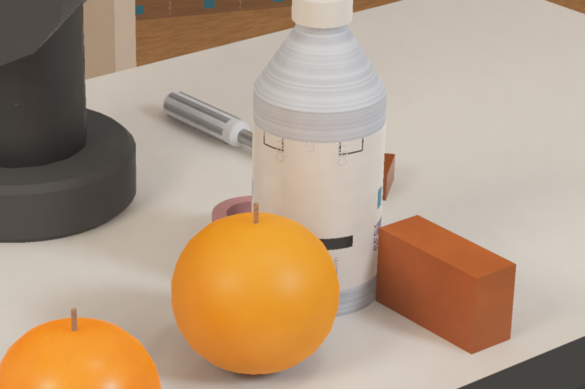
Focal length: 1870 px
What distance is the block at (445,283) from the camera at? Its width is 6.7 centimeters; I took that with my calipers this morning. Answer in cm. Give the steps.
True span = 6.7 cm, as given
Edges: (423, 326), (466, 239)
Apparent span = √((466 − 423)² + (326 − 239)²) = 97 px
Distance = focal length × true span ÷ apparent span = 1870 × 6.7 ÷ 97 = 129.2 cm
